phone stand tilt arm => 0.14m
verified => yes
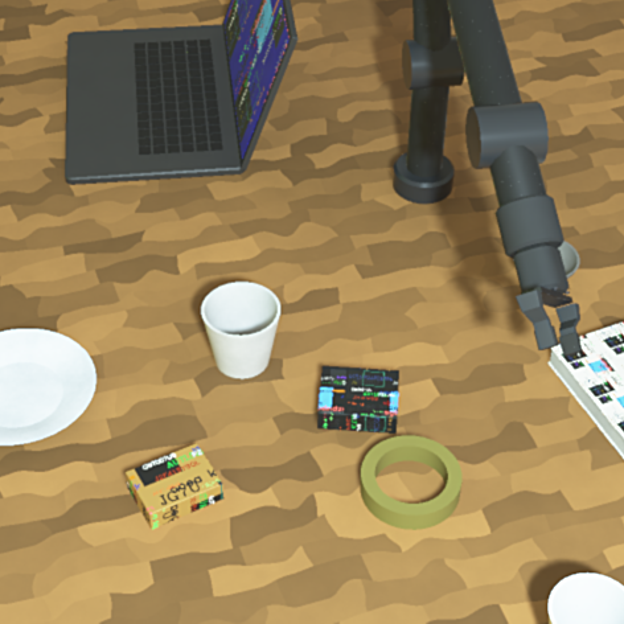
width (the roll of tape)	0.1m
